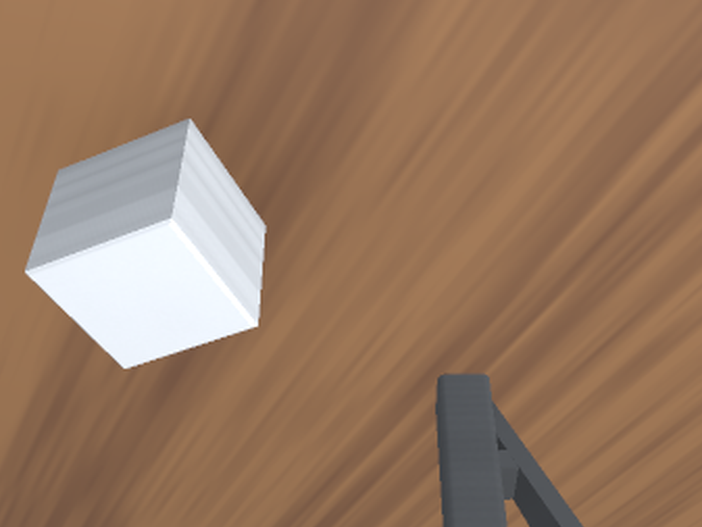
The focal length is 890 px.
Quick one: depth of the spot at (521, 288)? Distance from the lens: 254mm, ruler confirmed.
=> 254mm
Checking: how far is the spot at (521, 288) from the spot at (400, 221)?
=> 44mm
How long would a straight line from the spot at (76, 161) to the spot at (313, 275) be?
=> 69mm
